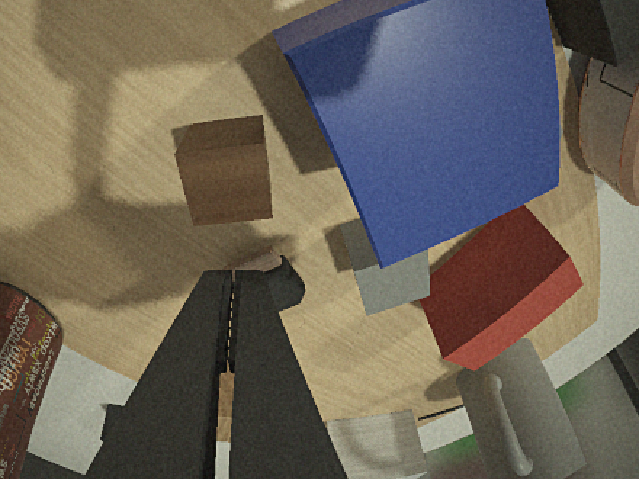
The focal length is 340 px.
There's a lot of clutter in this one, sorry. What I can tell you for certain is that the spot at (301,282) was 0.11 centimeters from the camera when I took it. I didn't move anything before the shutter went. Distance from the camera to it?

About 14.2 centimeters, going by the photo. Is 0.11 centimeters a typo?

